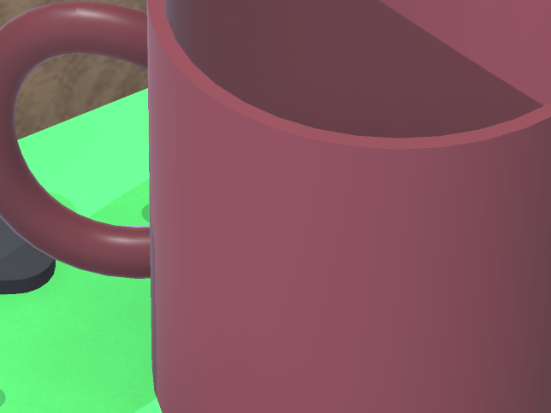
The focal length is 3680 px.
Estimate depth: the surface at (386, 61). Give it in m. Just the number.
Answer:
0.724
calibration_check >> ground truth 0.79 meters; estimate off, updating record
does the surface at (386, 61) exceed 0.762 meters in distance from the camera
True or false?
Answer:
true
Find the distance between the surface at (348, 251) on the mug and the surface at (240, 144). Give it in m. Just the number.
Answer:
0.03
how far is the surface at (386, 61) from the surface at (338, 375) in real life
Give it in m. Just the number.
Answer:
0.092
